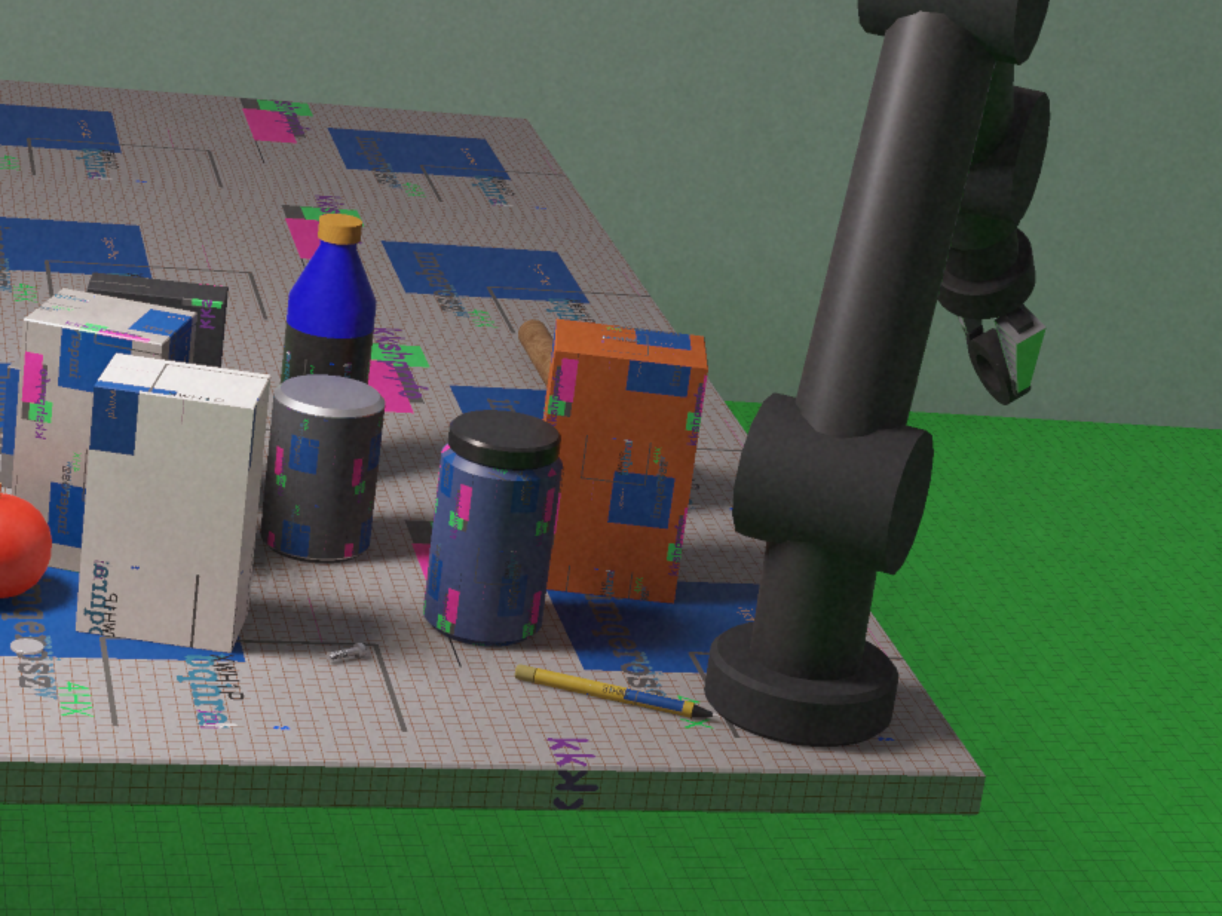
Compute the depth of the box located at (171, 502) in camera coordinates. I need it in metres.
1.87
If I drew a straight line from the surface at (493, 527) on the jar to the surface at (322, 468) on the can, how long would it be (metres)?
0.16
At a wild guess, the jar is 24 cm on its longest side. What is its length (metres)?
0.15
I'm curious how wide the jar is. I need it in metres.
0.08
